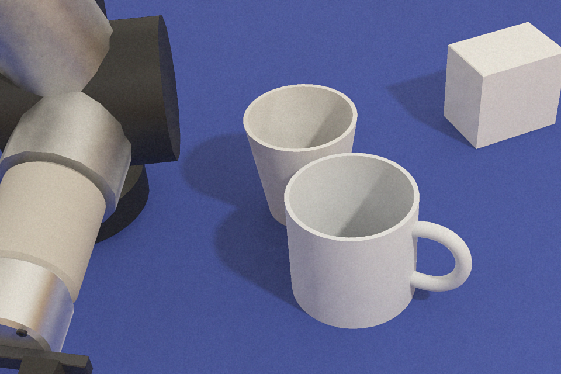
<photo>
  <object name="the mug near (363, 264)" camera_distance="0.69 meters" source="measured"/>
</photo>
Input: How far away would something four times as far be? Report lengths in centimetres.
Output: It works out to 276 cm.
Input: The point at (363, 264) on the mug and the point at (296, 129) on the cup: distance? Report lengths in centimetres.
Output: Straight line: 20.9 cm.
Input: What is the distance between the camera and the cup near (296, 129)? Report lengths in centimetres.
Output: That's 85.6 cm.
